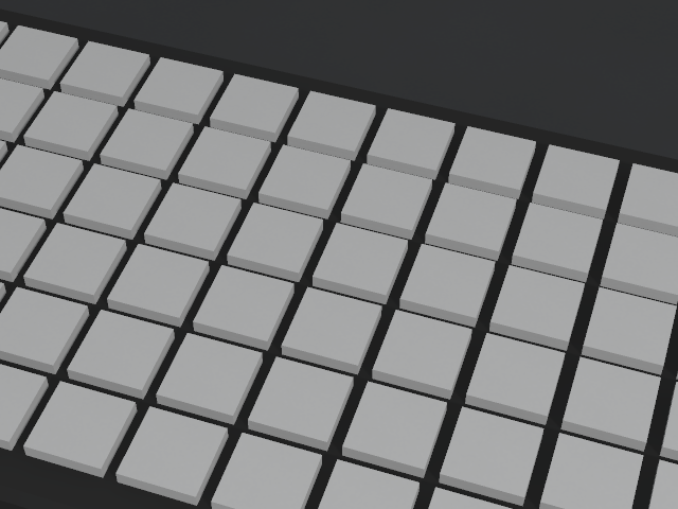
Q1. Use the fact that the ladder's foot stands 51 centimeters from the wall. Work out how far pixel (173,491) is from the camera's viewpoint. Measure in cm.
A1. 26.1

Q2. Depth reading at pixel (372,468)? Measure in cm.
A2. 26.8

